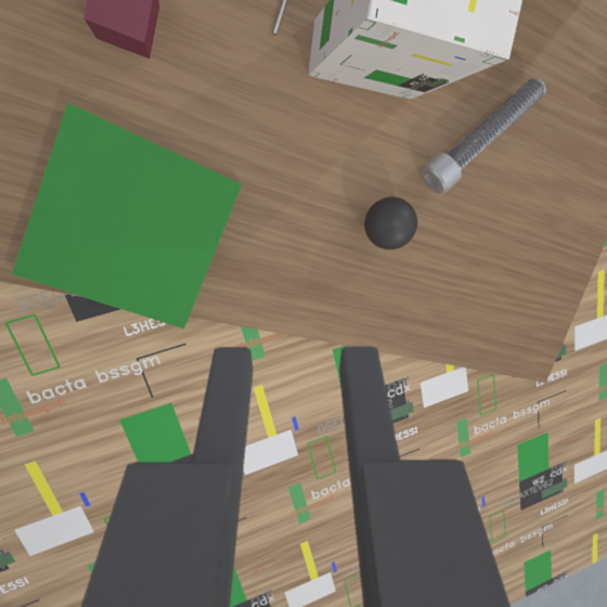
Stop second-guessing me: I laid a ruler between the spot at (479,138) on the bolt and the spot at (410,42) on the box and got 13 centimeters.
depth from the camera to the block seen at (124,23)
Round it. Approx. 22 centimeters
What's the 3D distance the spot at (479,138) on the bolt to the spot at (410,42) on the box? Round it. 13 centimeters
